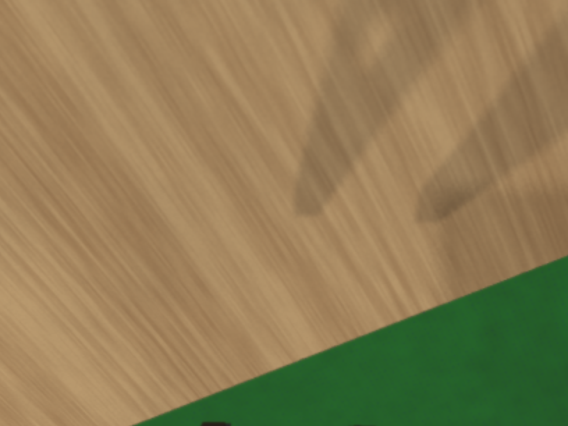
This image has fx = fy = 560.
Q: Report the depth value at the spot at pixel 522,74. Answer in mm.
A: 102 mm
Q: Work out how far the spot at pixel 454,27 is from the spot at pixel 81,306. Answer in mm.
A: 104 mm
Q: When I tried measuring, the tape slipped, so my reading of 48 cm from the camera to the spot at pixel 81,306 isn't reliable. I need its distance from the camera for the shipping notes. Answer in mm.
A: 137 mm
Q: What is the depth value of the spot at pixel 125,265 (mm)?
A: 130 mm
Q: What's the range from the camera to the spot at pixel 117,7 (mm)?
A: 102 mm
